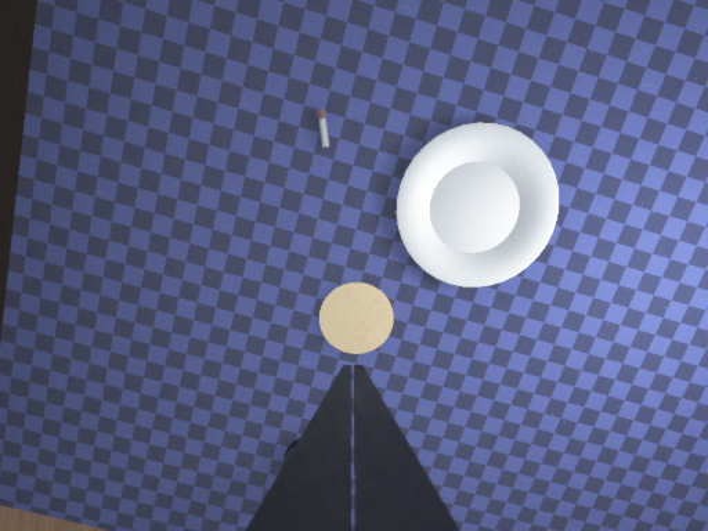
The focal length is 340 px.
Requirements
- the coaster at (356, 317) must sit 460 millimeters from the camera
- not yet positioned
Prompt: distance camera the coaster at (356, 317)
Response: 471 millimeters

